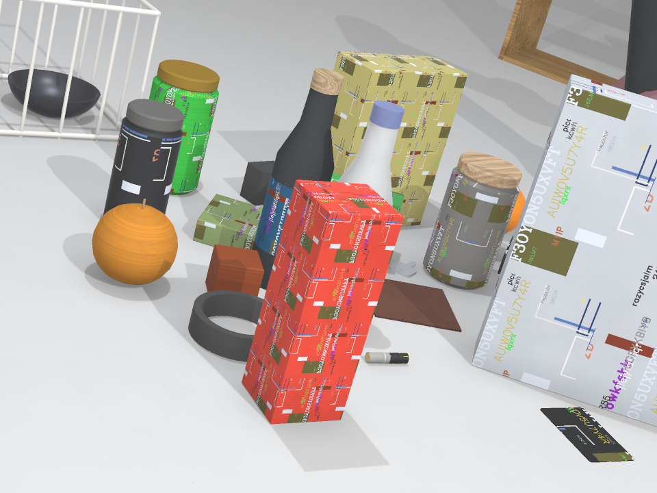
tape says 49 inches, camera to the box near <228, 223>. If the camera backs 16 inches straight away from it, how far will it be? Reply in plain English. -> Going by the figure you gave, it's 65 inches.
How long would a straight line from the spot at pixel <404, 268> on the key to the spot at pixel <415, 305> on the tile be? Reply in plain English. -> In the real scene, the spot at pixel <404, 268> on the key and the spot at pixel <415, 305> on the tile are separated by 3.5 inches, point to point.
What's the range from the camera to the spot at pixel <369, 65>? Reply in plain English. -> Relative to the camera, the spot at pixel <369, 65> sits at a depth of 51.2 inches.
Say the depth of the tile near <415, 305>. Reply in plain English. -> Relative to the camera, the tile near <415, 305> sits at a depth of 48.7 inches.
